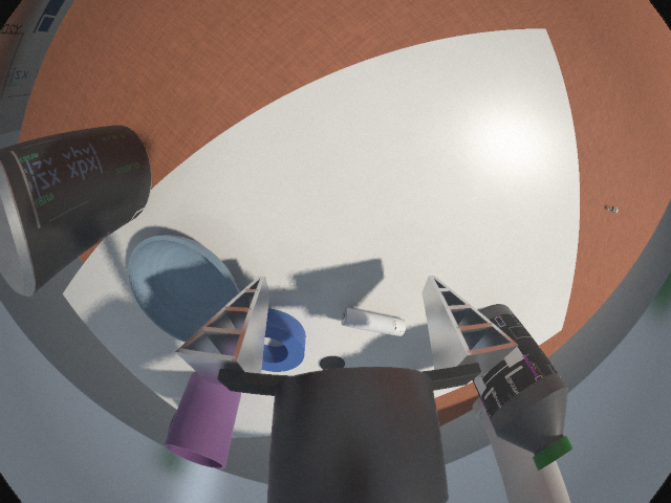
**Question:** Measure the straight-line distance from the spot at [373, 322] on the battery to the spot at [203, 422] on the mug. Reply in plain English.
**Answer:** Straight-line distance, the spot at [373, 322] on the battery to the spot at [203, 422] on the mug: 189 mm.

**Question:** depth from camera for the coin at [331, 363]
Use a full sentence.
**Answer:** Measured from the camera, the coin at [331, 363] is 217 mm away.

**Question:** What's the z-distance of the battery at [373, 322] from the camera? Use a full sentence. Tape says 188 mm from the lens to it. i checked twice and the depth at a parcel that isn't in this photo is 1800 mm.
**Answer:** The camera sees the battery at [373, 322] at a depth of 188 mm.

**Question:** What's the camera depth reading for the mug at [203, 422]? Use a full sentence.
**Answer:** The mug at [203, 422] has a depth from the camera of 183 mm.

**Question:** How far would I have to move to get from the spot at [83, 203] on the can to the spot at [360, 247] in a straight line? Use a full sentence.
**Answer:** In the real scene, the spot at [83, 203] on the can and the spot at [360, 247] are separated by 174 mm, point to point.

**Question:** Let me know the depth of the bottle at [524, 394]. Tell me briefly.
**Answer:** The depth of the bottle at [524, 394] is 122 mm.

